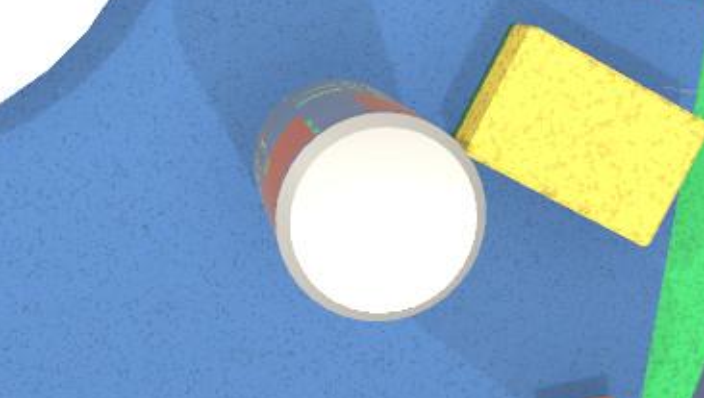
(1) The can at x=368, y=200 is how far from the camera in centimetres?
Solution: 35.9
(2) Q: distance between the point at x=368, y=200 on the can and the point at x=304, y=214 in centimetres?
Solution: 2
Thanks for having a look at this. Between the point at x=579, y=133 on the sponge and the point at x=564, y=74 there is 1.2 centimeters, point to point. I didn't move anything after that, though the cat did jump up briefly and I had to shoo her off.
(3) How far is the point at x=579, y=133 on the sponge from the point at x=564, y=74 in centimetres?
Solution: 1.2
